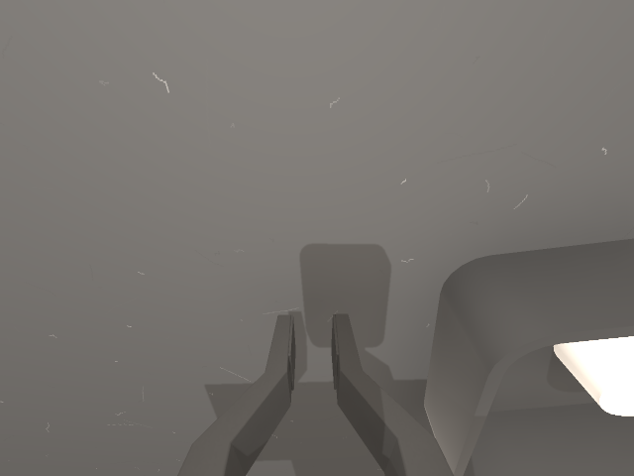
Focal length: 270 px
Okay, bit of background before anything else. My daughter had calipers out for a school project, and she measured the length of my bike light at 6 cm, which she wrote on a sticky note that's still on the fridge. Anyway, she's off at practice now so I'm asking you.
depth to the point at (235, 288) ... 13 cm.
